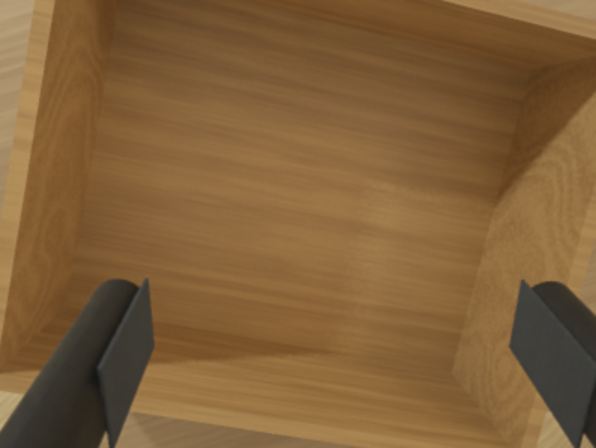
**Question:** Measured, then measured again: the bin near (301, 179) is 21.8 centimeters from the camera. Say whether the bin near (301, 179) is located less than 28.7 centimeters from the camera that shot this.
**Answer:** yep

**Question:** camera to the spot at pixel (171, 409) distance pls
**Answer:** ~16.7 centimeters

